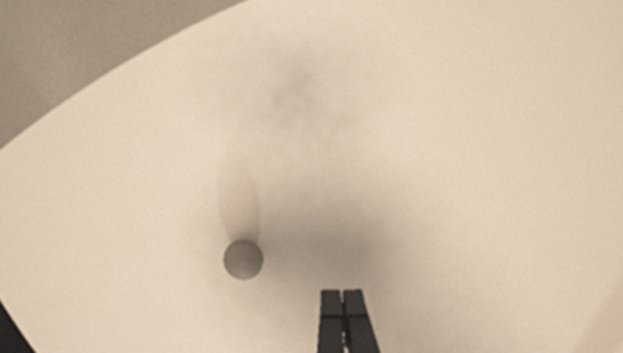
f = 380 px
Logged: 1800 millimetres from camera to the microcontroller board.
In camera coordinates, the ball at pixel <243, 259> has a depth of 256 millimetres.
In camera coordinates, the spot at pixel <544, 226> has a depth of 292 millimetres.
